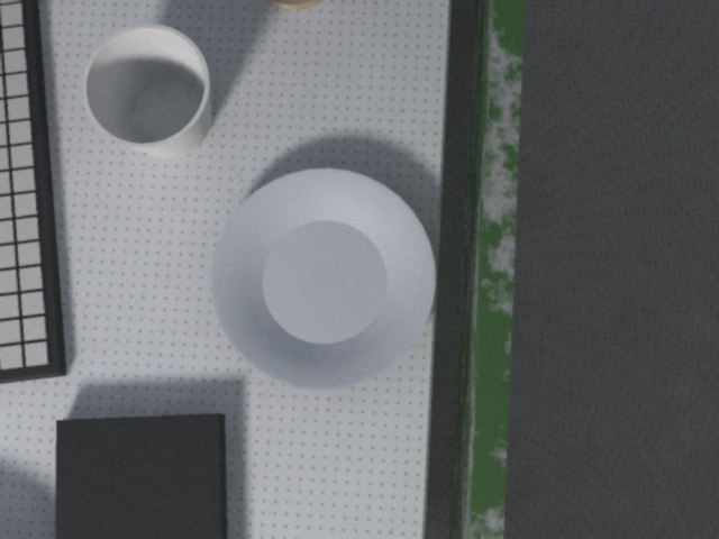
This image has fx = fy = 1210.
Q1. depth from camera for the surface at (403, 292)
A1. Depth: 89.3 cm.

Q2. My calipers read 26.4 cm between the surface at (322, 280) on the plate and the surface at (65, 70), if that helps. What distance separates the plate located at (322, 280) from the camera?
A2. That's 90.4 cm.

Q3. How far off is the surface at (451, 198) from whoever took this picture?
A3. That's 161.5 cm.

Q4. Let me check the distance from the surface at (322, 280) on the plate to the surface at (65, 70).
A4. It's 26.4 cm, as stated.

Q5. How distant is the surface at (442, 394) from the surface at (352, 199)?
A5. I get 71.4 cm.

